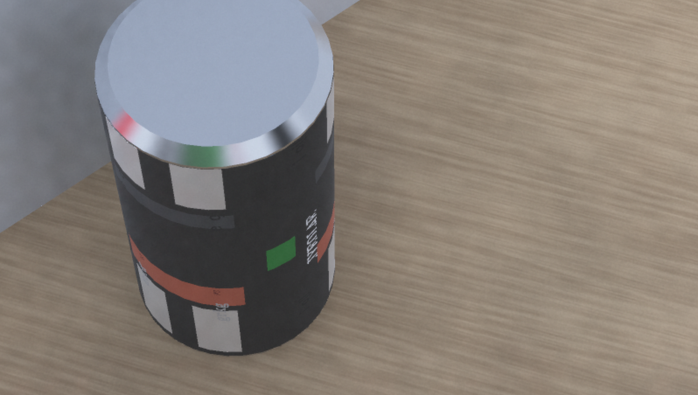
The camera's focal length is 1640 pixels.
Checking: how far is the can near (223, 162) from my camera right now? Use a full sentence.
The distance between the lens and the can near (223, 162) is 43.5 cm.

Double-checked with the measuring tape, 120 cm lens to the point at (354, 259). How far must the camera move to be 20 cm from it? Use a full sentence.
It works out to 100 cm.

